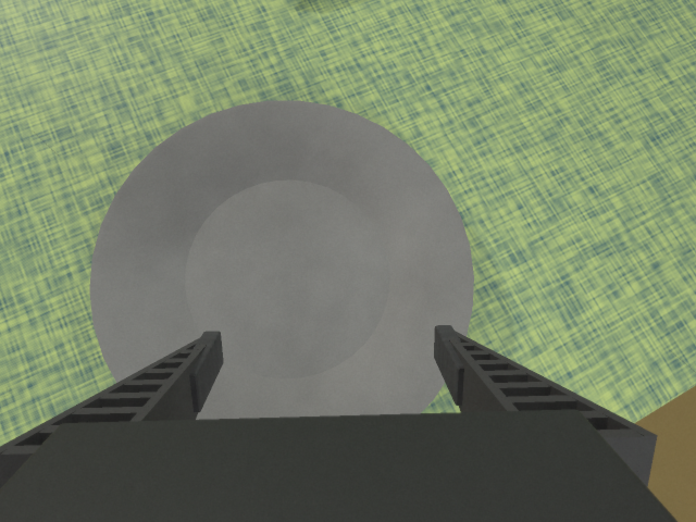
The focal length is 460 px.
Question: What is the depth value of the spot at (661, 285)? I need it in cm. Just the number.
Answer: 26.8

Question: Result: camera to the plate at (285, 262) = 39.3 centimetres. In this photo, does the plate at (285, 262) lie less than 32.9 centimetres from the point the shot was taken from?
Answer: no

